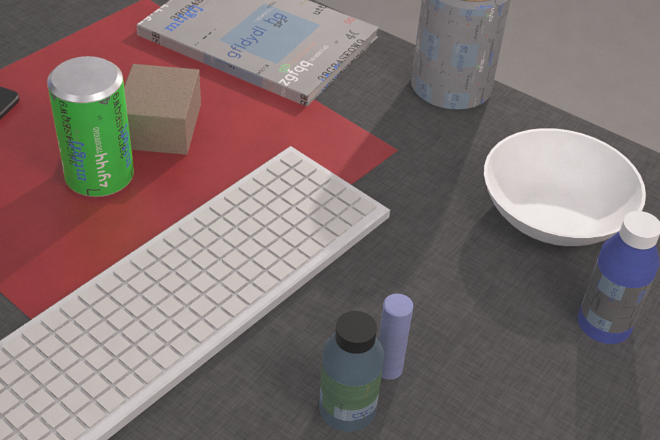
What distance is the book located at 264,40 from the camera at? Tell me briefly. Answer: Roughly 44.5 inches.
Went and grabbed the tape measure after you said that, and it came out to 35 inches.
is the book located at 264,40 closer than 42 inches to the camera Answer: yes
